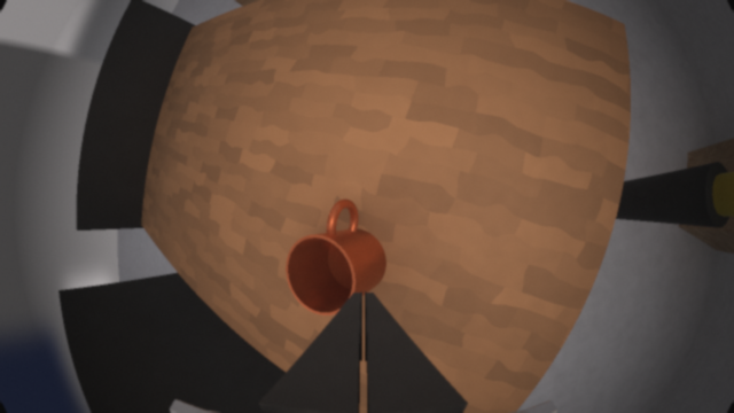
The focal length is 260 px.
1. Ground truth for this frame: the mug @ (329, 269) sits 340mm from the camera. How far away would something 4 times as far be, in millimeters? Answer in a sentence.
That would be 1360mm.
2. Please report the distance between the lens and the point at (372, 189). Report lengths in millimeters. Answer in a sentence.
The camera sees the point at (372, 189) at a depth of 321mm.
